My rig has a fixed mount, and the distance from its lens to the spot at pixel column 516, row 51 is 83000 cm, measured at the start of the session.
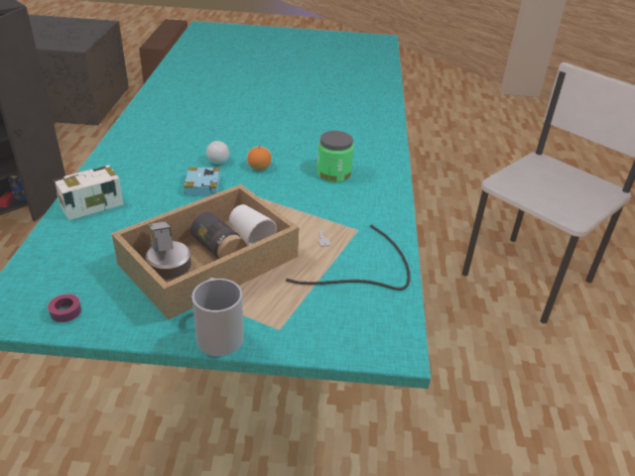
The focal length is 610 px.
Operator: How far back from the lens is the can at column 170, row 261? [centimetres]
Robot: 117 cm.
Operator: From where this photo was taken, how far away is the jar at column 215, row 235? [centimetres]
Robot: 120.4 cm.
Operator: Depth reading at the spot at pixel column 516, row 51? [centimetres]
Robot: 83000 cm can't be right. It looks like about 404.2 cm.
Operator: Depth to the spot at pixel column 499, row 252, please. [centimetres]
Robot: 278.3 cm.
